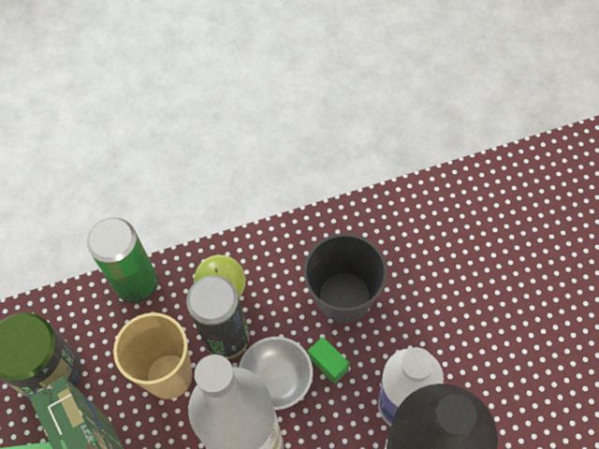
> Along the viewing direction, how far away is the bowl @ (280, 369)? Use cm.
Somewhere near 96.3 centimeters.
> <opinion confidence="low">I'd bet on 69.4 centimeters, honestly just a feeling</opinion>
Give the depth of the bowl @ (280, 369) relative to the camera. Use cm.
Roughly 96.3 centimeters.
